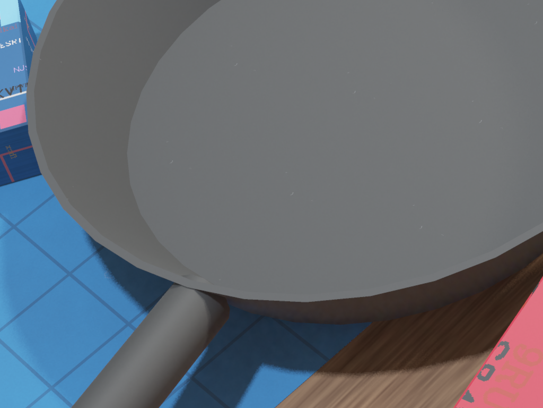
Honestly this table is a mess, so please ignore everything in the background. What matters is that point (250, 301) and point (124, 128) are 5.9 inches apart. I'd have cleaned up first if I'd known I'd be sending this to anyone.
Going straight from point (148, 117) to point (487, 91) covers 5.6 inches.
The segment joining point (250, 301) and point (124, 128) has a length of 5.9 inches.
